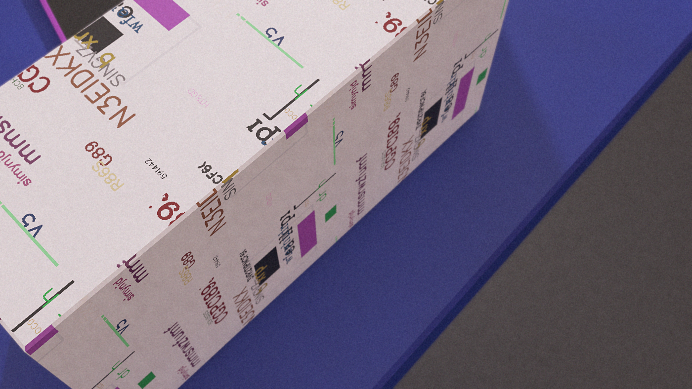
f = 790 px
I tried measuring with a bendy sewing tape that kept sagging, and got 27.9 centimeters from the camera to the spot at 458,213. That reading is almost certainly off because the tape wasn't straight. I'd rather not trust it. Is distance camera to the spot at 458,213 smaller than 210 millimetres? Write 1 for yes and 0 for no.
0
